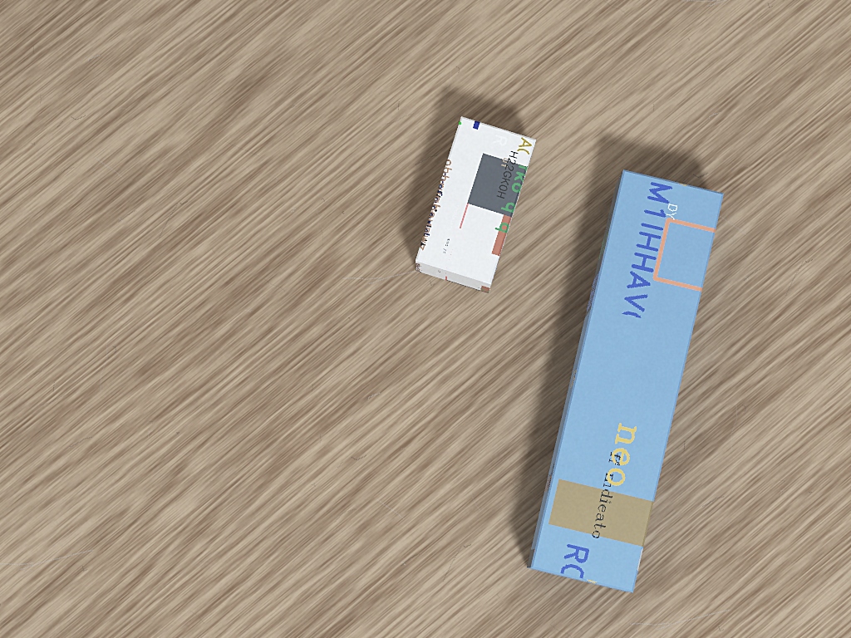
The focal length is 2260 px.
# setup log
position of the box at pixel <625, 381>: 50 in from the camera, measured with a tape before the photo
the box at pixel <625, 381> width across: 2 in
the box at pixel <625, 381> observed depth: 50 in
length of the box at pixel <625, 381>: 9 in
